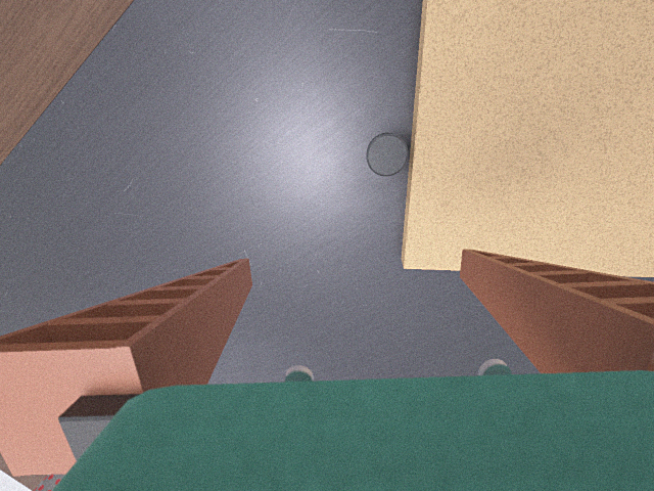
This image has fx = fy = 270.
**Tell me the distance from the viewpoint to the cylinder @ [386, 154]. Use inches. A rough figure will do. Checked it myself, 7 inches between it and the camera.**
7 inches

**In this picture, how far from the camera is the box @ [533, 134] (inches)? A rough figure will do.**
Approximately 6 inches

